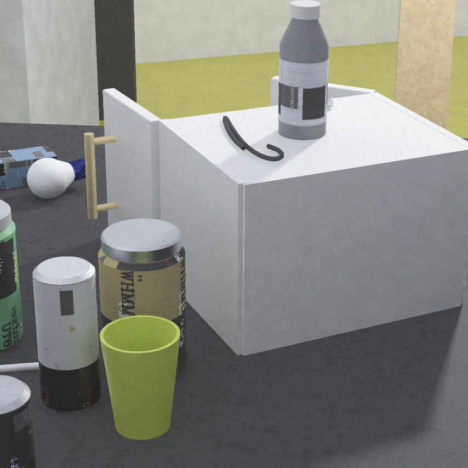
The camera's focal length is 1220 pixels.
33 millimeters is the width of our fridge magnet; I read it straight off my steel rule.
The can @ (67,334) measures 52 millimeters across.
